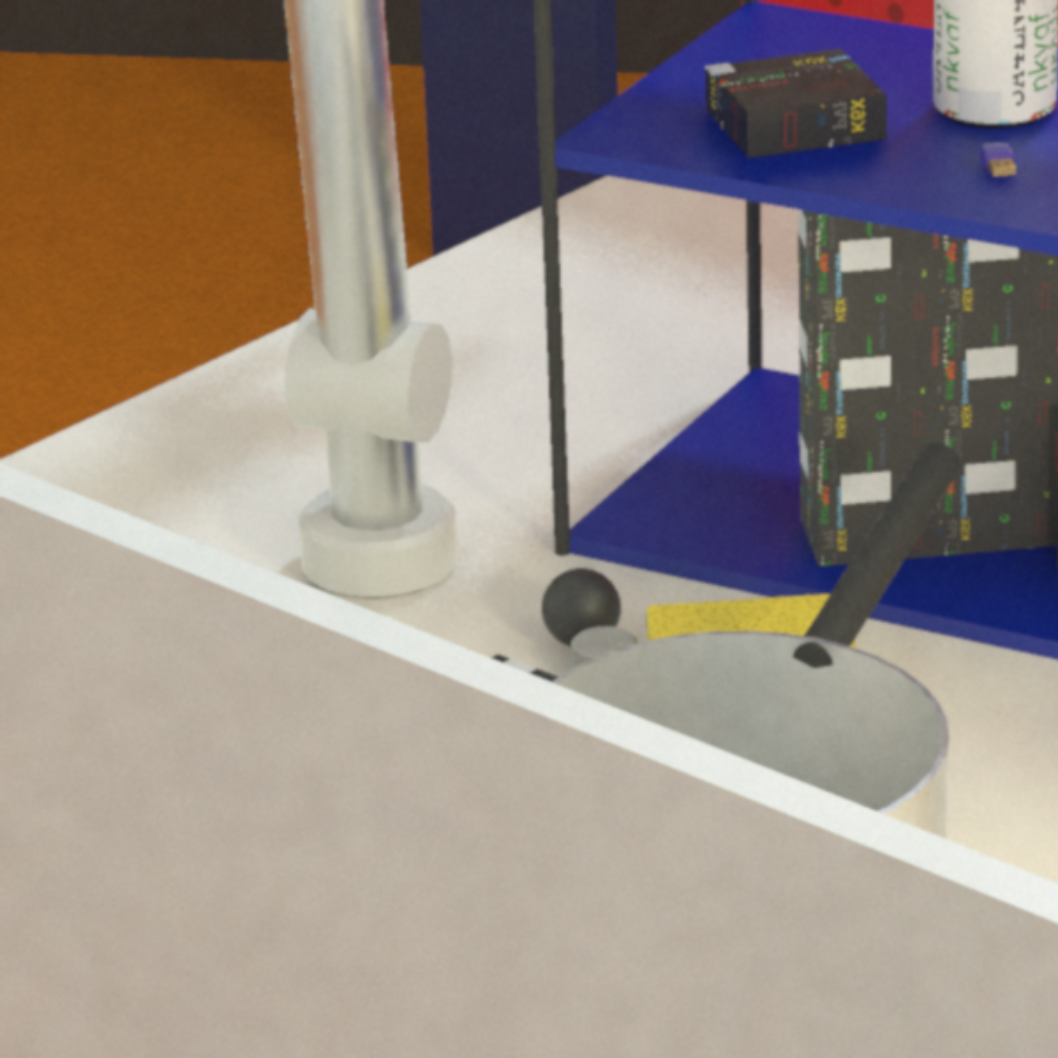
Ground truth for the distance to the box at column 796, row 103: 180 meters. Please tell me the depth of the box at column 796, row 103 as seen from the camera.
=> That 180 meters doesn't fit this picture. I'd estimate 2.3 meters.
